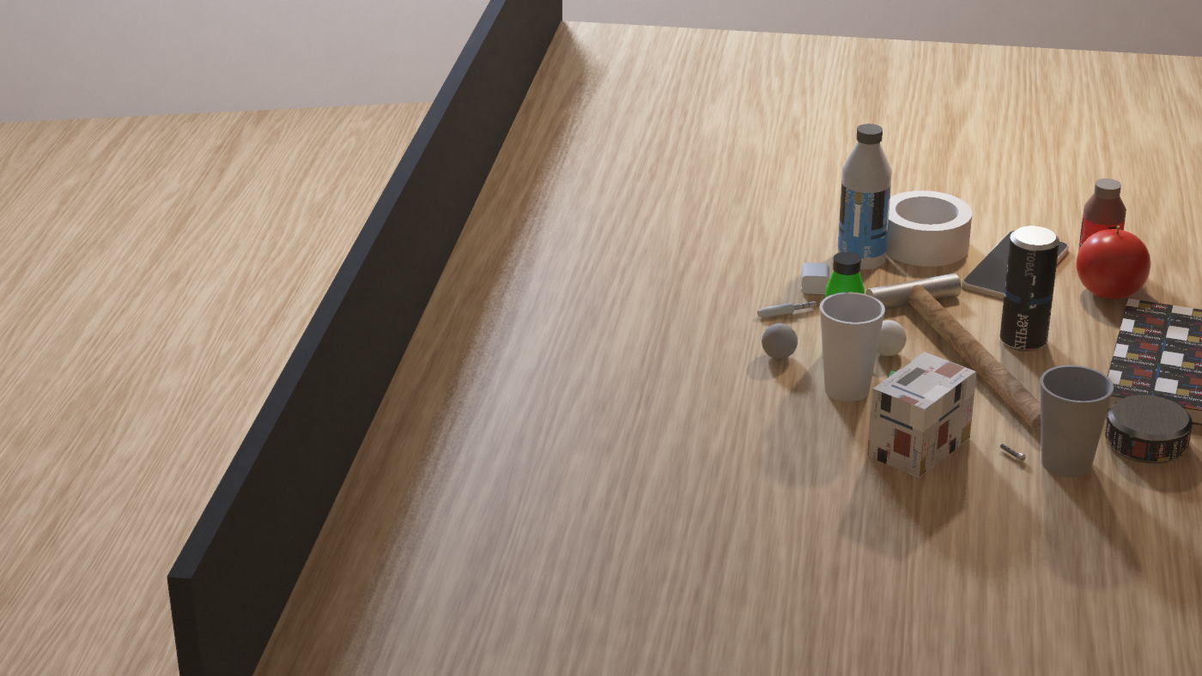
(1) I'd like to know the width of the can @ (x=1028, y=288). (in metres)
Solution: 0.05
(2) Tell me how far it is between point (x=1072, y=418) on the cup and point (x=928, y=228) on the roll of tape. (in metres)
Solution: 0.48
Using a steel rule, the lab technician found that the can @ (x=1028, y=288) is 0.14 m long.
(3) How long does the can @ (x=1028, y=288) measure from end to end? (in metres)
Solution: 0.14
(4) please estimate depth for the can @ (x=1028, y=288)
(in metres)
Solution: 2.33
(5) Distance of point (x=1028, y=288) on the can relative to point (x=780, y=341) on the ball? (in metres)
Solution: 0.28
